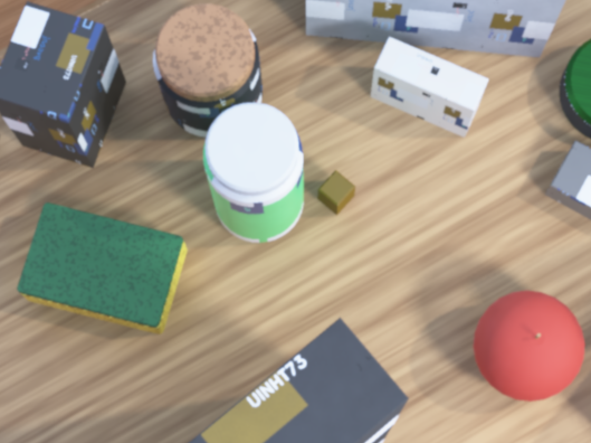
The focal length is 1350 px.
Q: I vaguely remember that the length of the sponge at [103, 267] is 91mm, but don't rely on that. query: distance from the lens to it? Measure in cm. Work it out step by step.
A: Physical size ~ 11.5 cm
Edges: (29, 249), (176, 286)
Size in the image = sqrt((176 - 29)**2 + (286 - 249)**2) = 152 px
Depth = focal length * physical size / size in the image = 1350 * 11.5 / 152 = 102.1 cm
